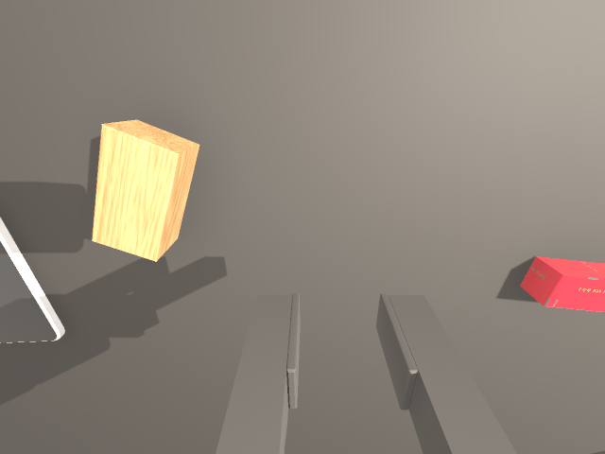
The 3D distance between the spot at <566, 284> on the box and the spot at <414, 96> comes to 0.168 m.
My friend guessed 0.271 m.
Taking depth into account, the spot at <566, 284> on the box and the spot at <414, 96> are 0.168 m apart.
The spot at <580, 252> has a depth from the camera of 0.209 m.
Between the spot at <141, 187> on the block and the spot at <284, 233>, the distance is 0.096 m.
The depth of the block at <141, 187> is 0.155 m.
